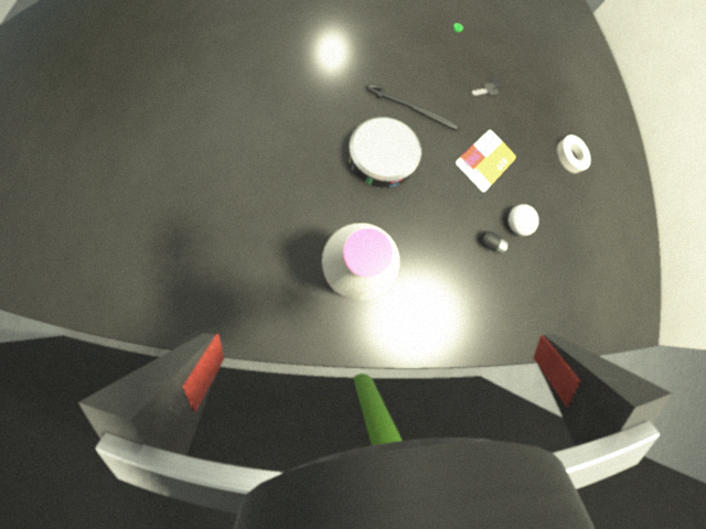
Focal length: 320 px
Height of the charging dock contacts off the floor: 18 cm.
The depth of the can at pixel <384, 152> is 35 cm.
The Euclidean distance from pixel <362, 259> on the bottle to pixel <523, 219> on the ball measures 27 cm.
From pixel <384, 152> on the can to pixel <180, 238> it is 27 cm.
